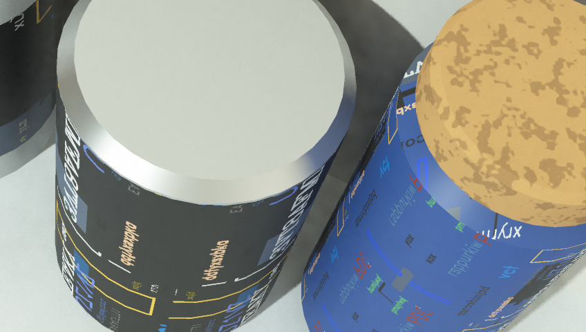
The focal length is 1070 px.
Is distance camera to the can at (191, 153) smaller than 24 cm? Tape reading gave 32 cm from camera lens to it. no
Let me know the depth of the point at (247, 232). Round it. 34 cm
